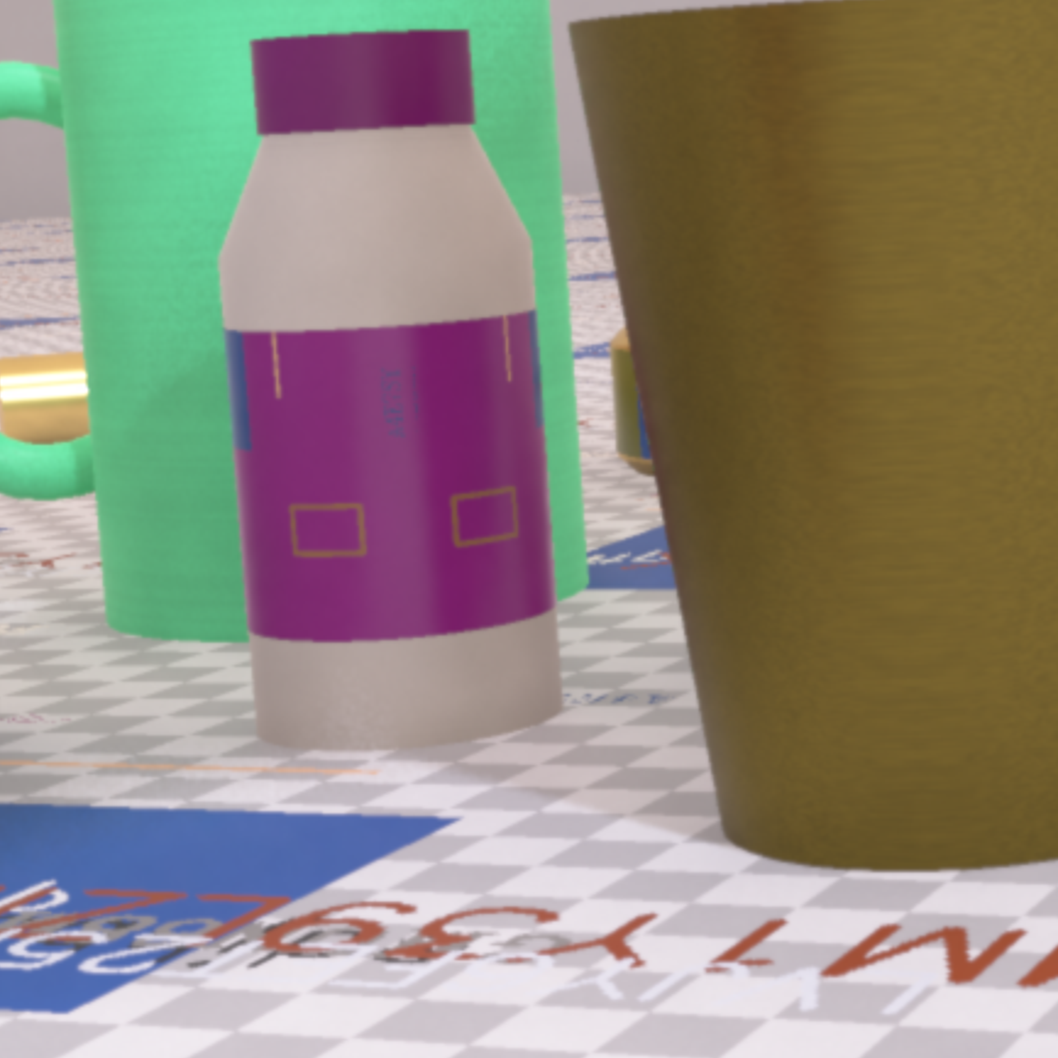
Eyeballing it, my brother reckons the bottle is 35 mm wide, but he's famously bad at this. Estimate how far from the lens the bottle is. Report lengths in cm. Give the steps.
True size ≈ 4.2 cm
Edge pixels: (231, 401), (540, 377)
Size in the image = √((540 - 231)² + (401 - 377)²) = 310 px
Focal length ≈ 3040 px
Distance from the camera = focal length · true size / size in the image = 3040 · 4.2 / 310 = 41.2 cm
